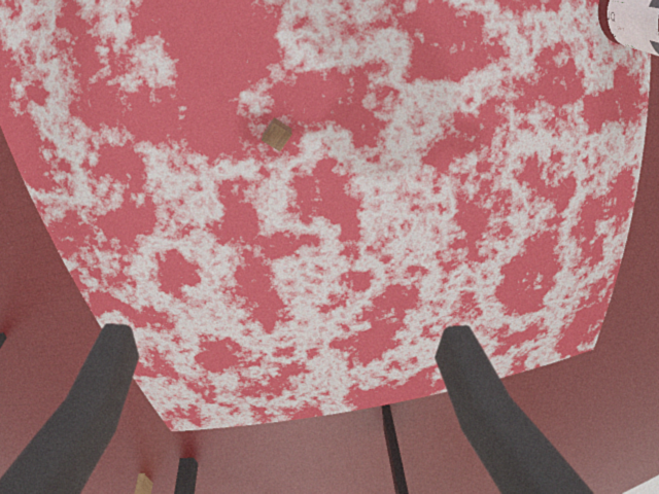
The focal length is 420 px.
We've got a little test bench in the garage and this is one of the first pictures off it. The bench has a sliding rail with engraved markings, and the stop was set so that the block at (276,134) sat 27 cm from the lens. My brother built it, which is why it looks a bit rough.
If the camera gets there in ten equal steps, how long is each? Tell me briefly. That comes to 2.7 cm.
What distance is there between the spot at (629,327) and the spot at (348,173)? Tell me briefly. 171.3 cm
